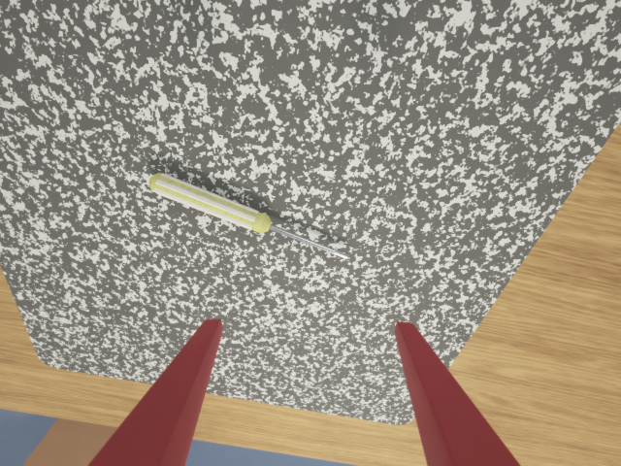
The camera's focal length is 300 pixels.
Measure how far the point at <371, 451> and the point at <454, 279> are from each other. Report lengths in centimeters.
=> 25.2 centimeters
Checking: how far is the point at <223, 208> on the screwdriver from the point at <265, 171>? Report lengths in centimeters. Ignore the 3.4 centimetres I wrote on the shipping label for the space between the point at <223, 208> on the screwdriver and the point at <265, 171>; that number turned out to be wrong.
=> 3.3 centimeters
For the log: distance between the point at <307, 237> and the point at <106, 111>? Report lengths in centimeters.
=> 13.6 centimeters
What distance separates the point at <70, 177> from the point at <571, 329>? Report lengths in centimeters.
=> 36.9 centimeters
